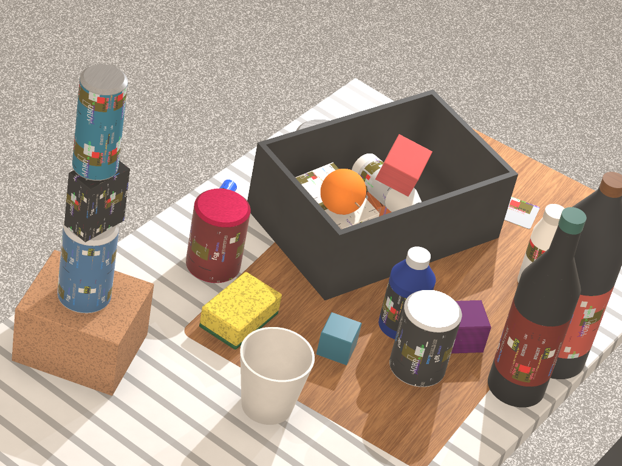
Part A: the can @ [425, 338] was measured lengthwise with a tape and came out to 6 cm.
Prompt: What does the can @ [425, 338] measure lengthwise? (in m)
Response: 0.06 m.

